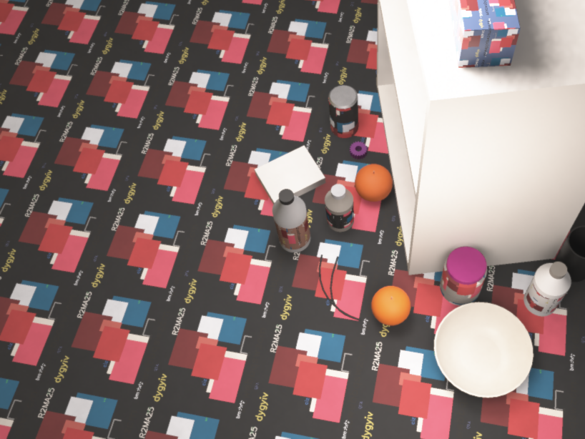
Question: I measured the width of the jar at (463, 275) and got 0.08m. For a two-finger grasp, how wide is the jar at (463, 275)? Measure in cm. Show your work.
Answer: Real span = 8.0 cm (given)
There's nothing to calculate: the width is 8.0 cm.
